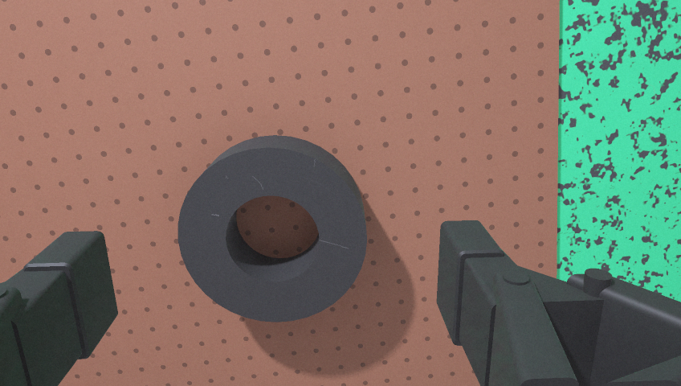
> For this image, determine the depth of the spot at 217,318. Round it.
21 centimetres
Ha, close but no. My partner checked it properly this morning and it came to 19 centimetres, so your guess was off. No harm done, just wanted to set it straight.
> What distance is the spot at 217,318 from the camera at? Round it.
19 centimetres
